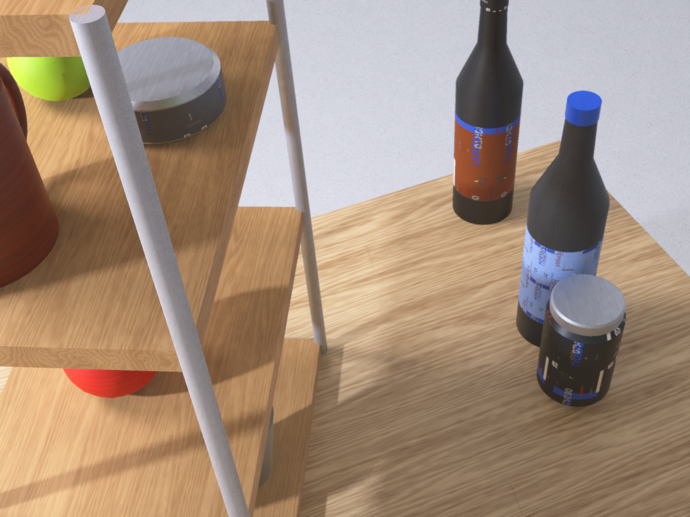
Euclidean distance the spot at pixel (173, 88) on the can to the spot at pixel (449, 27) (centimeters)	228.5
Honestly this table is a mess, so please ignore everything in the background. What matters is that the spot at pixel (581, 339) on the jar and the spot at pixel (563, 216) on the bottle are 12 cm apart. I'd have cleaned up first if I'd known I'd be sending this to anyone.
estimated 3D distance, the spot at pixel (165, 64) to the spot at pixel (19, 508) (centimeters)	33.6
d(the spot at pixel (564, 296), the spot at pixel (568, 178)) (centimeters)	11.7
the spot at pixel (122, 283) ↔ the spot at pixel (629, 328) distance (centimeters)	66.7
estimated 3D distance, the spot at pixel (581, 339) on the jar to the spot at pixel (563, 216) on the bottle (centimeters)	12
